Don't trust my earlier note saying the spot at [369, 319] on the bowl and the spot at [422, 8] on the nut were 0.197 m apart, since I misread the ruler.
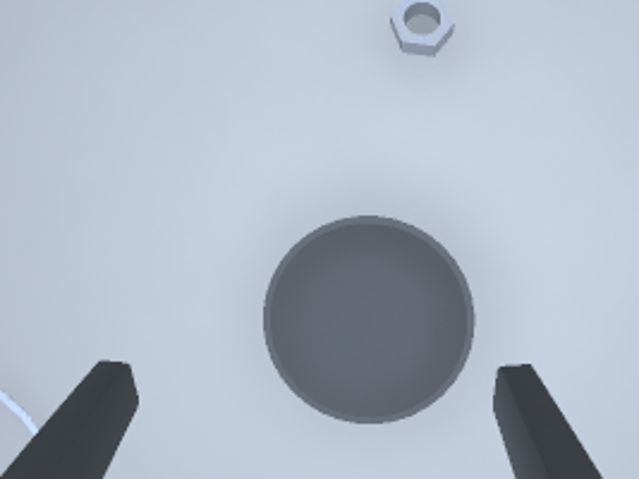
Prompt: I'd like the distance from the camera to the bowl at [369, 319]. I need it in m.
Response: 0.226 m.

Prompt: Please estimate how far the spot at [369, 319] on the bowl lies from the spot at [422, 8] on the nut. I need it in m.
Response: 0.143 m.

